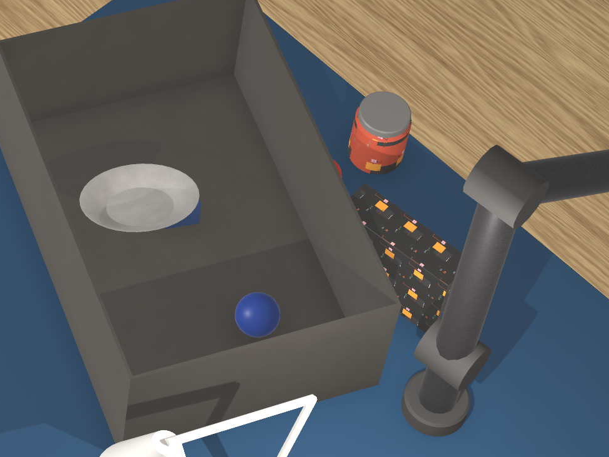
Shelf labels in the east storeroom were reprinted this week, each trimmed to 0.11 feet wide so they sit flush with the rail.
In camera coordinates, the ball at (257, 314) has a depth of 11 feet.
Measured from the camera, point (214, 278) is 12 feet away.
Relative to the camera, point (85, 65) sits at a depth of 12 feet.
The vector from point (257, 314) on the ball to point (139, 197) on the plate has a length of 1 foot.
